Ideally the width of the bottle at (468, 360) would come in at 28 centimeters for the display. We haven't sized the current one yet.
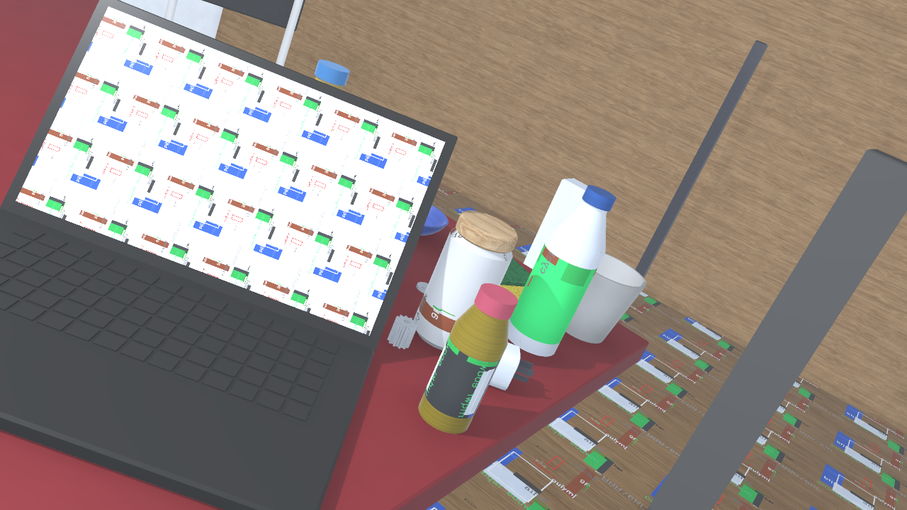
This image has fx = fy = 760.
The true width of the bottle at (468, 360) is 4.2 centimeters.
